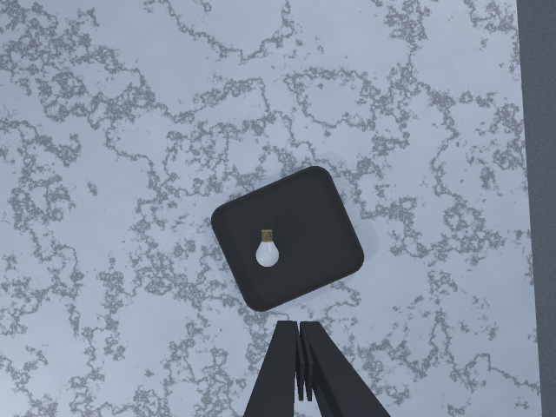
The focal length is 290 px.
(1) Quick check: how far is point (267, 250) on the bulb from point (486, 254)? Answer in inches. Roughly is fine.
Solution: 10 inches
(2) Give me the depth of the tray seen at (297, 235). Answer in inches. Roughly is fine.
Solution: 13 inches
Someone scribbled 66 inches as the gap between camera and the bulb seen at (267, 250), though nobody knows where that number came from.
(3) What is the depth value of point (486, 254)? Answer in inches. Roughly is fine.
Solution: 13 inches
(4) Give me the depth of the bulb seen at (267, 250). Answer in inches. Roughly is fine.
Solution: 12 inches
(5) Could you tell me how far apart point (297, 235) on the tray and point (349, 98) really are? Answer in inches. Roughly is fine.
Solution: 6 inches
